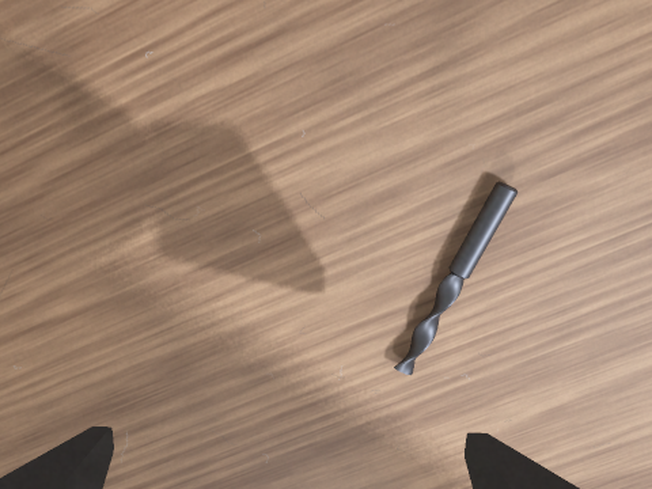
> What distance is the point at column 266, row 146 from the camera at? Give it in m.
approximately 0.163 m
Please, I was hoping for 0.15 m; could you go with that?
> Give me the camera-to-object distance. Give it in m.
approximately 0.163 m
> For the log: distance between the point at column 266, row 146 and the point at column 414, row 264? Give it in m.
approximately 0.057 m
